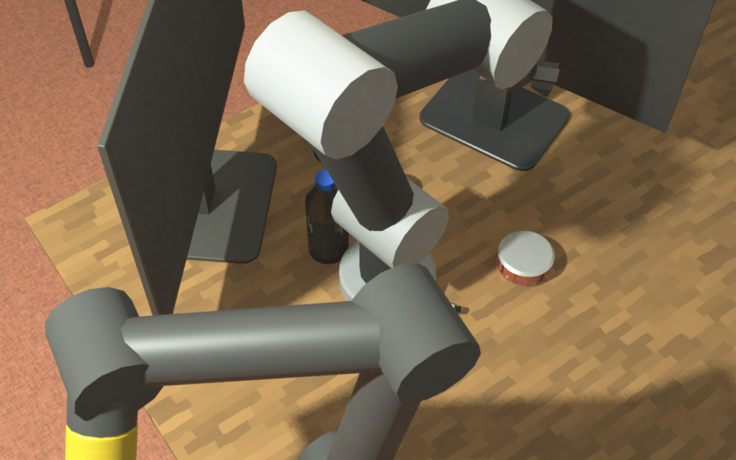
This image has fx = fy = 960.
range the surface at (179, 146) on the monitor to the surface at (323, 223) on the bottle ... 25 cm.
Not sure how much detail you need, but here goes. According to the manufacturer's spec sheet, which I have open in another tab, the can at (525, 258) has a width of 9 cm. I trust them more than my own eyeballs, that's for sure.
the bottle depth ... 149 cm.
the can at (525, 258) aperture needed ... 9 cm.
